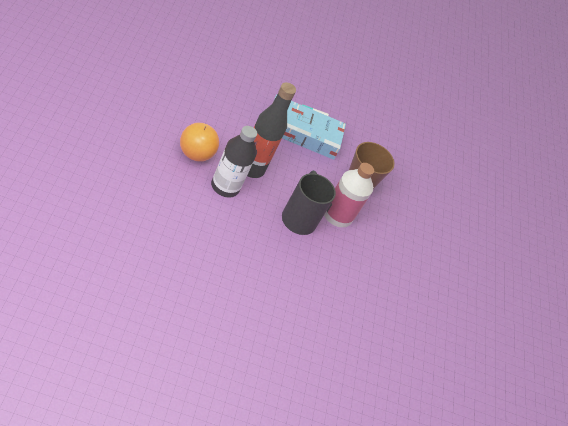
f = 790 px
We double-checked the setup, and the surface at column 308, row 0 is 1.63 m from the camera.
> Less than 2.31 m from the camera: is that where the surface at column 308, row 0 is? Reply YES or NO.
YES.
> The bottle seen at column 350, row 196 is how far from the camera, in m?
1.21
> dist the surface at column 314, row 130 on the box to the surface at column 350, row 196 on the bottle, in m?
0.18
